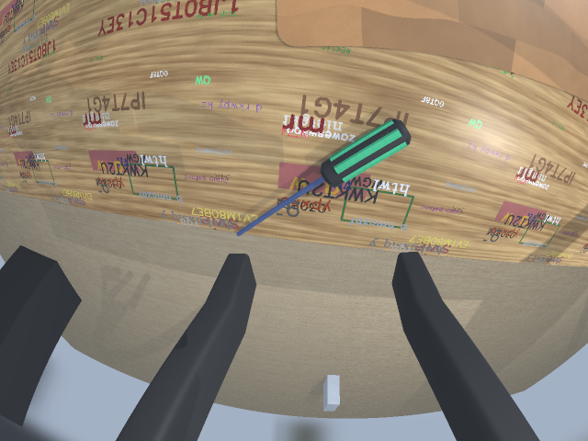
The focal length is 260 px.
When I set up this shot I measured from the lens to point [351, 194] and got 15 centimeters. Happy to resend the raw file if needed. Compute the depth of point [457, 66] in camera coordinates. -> 9.8 centimeters.
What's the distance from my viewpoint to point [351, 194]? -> It's 15 centimeters away.
